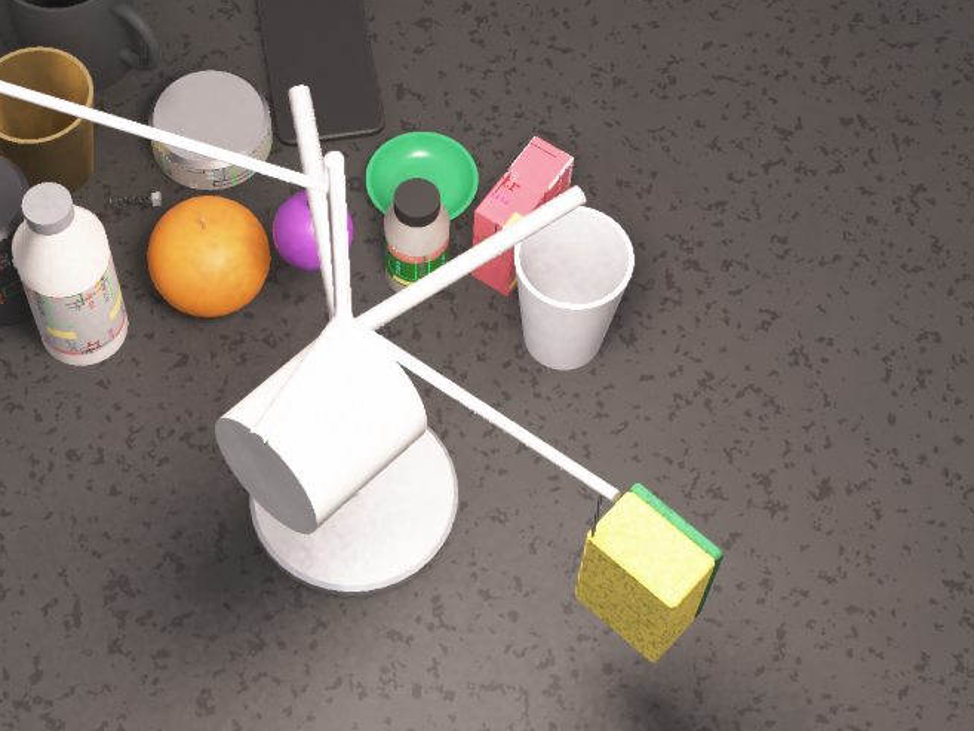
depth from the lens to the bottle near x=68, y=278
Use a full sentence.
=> Measured from the camera, the bottle near x=68, y=278 is 119.4 centimetres away.
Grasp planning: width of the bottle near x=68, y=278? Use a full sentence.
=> The span of the bottle near x=68, y=278 from edge to edge is 5.8 centimetres.
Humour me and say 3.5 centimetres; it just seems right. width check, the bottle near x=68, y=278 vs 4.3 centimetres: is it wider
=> yep
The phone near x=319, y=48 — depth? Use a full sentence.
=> Along the camera's viewing axis, the phone near x=319, y=48 is 141.3 centimetres out.
